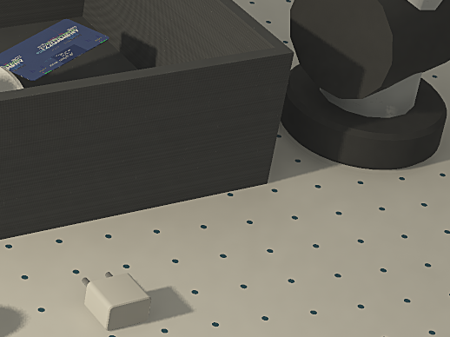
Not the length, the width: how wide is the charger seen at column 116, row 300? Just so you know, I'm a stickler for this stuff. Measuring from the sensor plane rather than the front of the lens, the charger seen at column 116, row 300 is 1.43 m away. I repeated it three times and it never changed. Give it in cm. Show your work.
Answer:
Distance ≈ 143.0 cm (your figure)
Edges: (86, 306), (146, 292)
Size in pixels = sqrt((146 - 86)^2 + (306 - 292)^2) = 62 px
Focal length ≈ 1790 px
Real size = distance * size in pixels / focal length = 143.0 * 62 / 1790 = 5.0 cm
